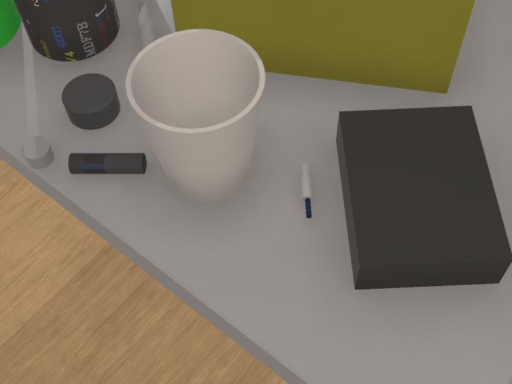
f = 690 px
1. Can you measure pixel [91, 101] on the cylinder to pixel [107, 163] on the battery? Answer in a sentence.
As the crow flies, pixel [91, 101] on the cylinder to pixel [107, 163] on the battery is 51 mm.
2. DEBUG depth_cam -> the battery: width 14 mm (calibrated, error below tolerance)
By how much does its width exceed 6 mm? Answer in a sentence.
Going by the figure you gave, it's 8 mm.
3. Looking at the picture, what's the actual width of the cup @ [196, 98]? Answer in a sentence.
The span of the cup @ [196, 98] from edge to edge is 77 mm.
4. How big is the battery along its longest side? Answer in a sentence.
The true length of the battery, not its pixel size, is 53 mm.
